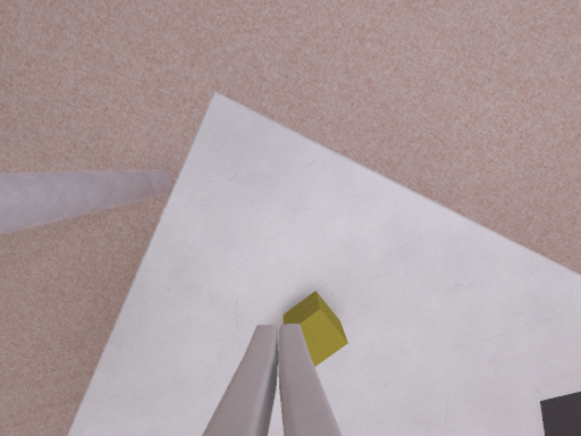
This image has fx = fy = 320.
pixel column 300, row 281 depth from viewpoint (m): 0.311
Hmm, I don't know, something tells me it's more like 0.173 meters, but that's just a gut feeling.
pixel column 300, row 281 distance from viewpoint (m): 0.311
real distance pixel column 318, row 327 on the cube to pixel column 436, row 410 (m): 0.178
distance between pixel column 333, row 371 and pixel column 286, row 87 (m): 0.922
